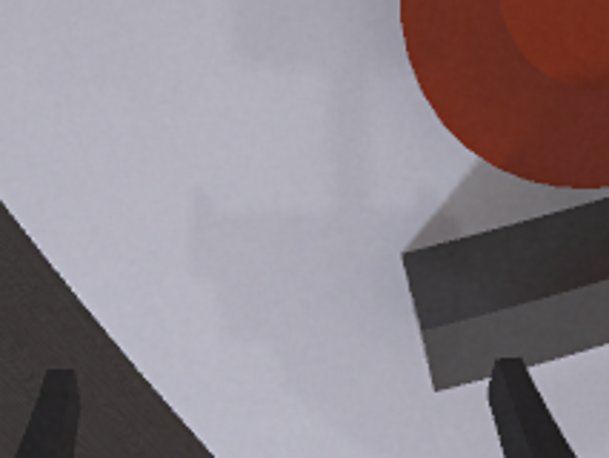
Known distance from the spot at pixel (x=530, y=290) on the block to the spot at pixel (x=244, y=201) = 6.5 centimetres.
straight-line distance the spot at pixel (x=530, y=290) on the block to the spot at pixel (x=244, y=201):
6.5 centimetres.
